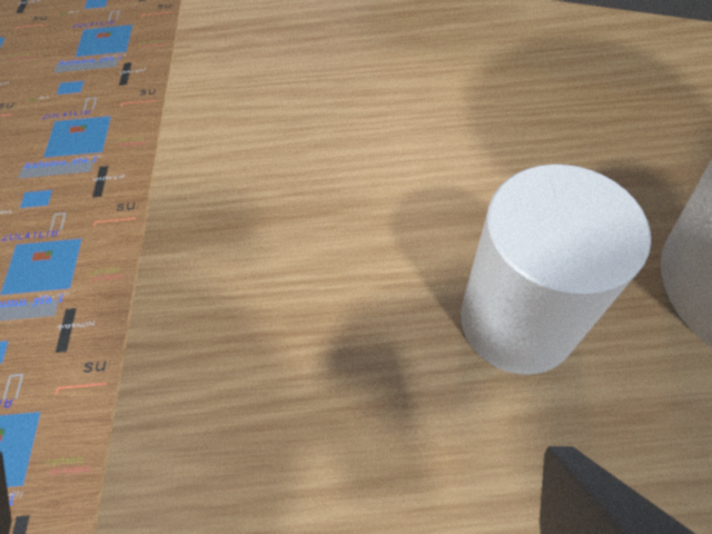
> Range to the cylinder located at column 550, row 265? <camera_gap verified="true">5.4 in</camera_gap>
5.4 in.
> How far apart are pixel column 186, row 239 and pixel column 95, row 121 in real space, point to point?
54 in.
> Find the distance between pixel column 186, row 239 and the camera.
9 in.
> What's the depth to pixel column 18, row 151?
53 in.
